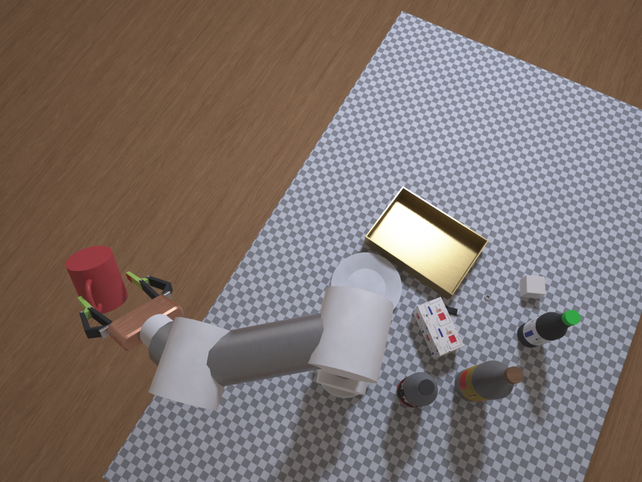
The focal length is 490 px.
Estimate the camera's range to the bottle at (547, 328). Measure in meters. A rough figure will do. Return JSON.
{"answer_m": 1.06}
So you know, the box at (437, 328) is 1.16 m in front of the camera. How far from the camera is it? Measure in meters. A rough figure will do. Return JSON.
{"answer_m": 1.16}
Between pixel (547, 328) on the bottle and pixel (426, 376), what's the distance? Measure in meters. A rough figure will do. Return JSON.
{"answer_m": 0.29}
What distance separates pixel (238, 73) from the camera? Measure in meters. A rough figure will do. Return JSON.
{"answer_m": 2.51}
